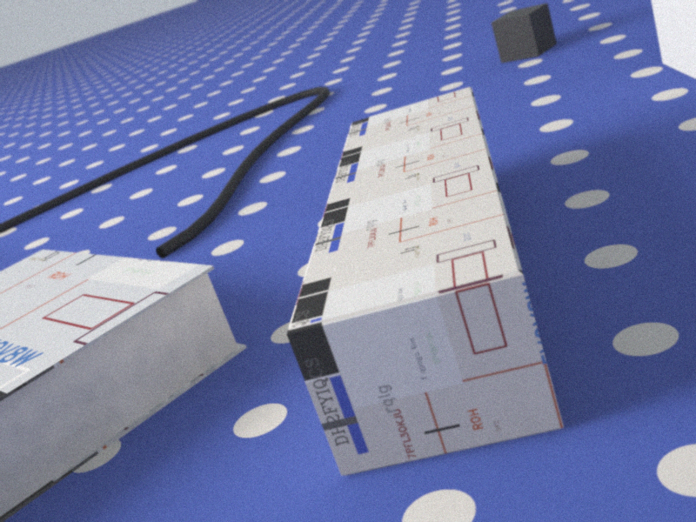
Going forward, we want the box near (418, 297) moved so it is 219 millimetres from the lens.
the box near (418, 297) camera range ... 171 millimetres
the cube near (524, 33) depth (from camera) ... 528 millimetres
